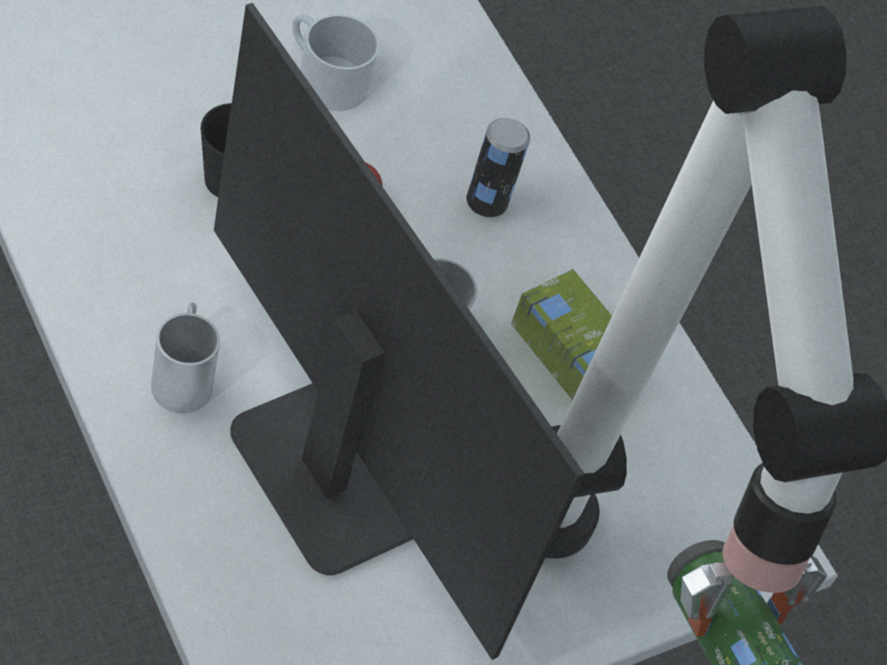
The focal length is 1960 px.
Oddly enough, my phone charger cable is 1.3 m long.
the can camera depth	2.33 m
